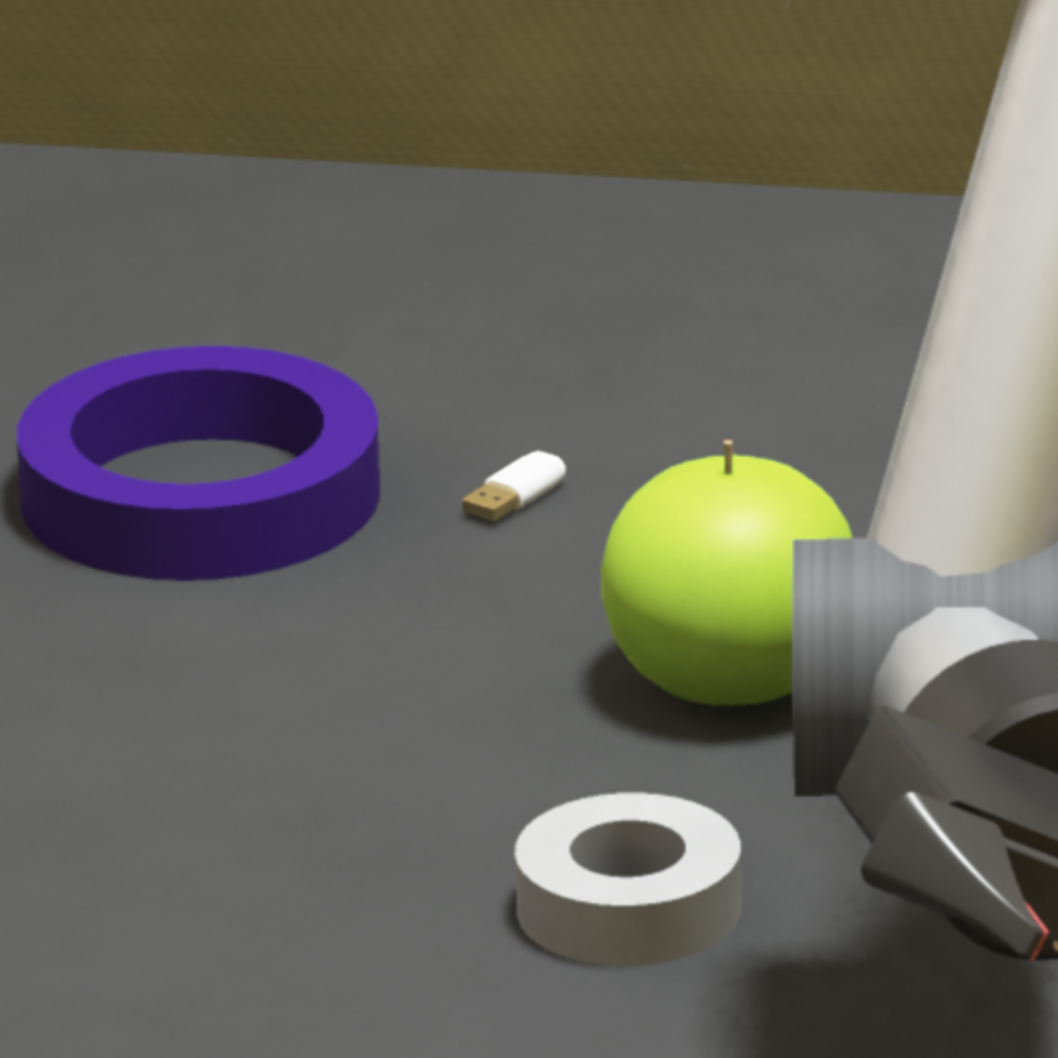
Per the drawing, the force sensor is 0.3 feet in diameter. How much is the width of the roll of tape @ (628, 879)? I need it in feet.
0.2 feet.
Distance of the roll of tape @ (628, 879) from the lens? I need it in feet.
7.6 feet.
